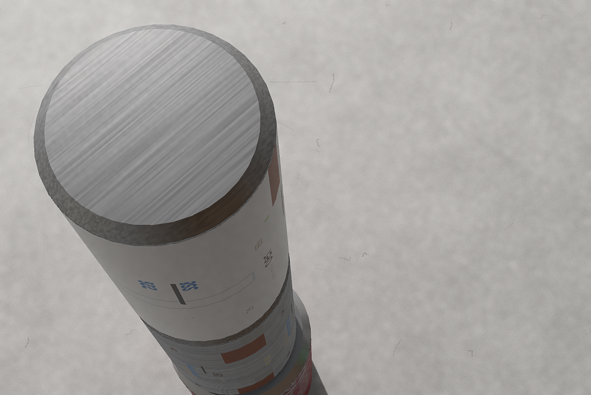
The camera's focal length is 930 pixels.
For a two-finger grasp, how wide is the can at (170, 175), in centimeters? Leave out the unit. 6.5
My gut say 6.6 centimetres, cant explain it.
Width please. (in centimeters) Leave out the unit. 6.5
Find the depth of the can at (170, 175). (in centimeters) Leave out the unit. 24.2
